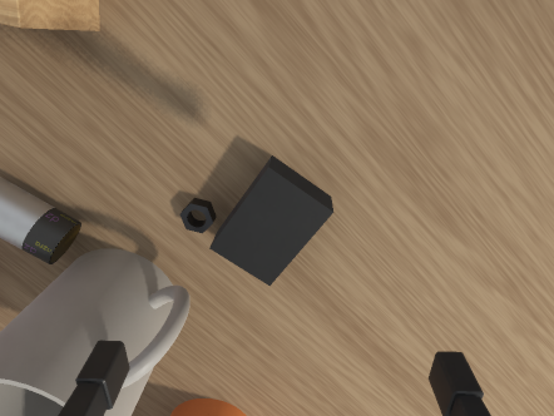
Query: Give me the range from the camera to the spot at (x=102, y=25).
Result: approx. 0.21 m
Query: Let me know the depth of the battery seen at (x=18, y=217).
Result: approx. 0.23 m
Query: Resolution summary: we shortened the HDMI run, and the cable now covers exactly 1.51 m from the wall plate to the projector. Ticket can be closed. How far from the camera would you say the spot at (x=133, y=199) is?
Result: approx. 0.26 m
